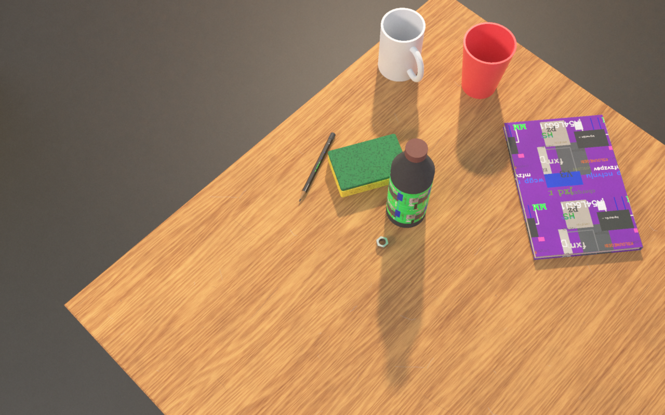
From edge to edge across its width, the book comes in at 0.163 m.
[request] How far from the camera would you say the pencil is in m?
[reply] Approximately 1.217 m
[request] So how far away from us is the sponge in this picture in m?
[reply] Approximately 1.195 m
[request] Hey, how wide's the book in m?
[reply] 0.163 m
